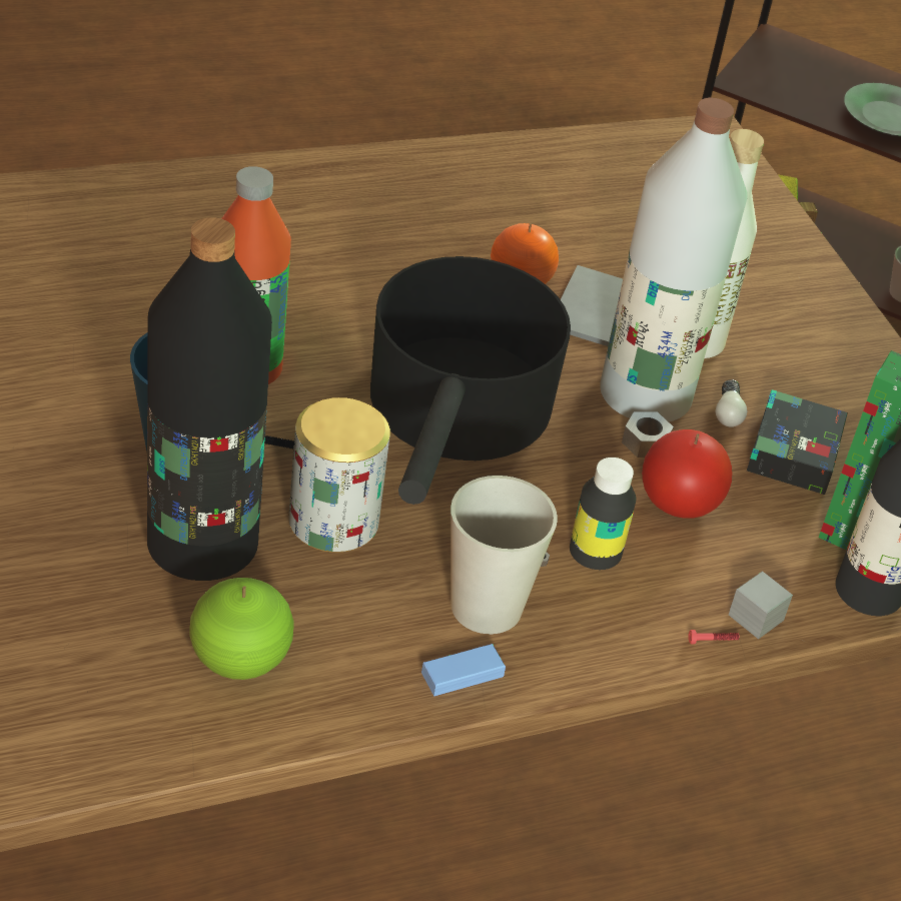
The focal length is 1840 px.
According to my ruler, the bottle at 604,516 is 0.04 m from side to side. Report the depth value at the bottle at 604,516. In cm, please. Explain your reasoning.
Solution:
Physical size = 4.0 cm, as given
Edges: (577, 506), (631, 520)
Apparent size = sqrt((631 - 577)^2 + (520 - 506)^2) = 56 px
Distance from the camera = focal length * physical size / apparent size = 1840 * 4.0 / 56 = 131.4 cm
